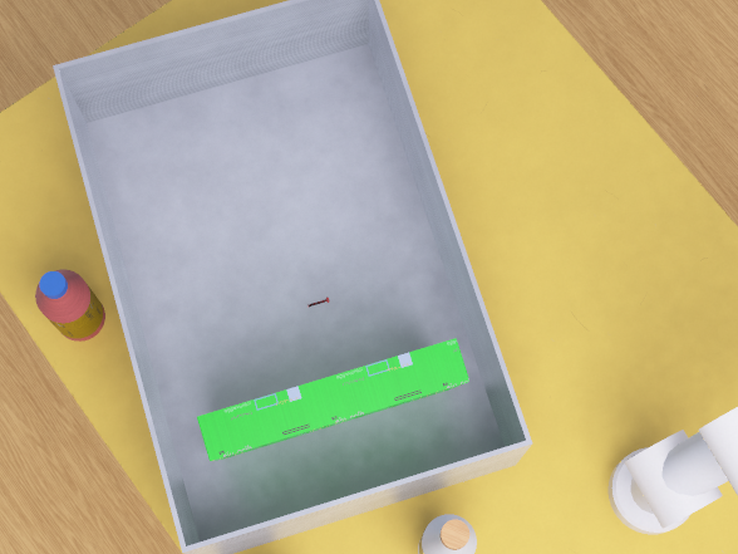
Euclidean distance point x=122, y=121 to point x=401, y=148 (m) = 0.37
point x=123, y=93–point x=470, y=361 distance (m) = 0.56
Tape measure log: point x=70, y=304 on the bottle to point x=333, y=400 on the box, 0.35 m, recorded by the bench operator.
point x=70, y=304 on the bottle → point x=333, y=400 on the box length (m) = 0.35
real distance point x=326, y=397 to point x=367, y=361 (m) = 0.23
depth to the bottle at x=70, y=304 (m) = 1.54
